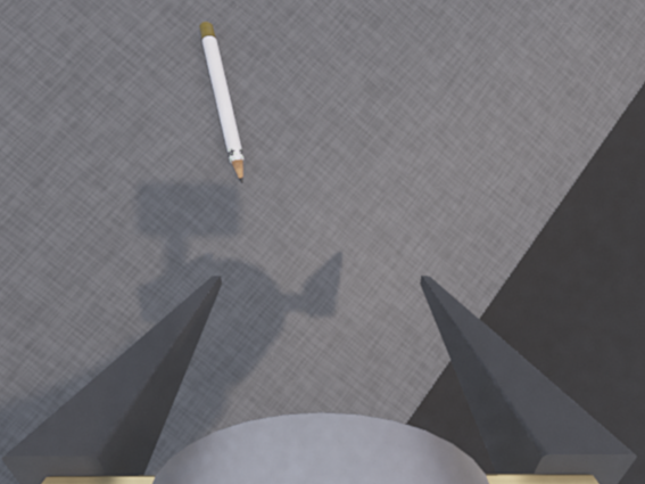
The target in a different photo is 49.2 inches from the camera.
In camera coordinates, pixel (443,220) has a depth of 10.1 inches.
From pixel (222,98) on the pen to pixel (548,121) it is 10.8 inches.
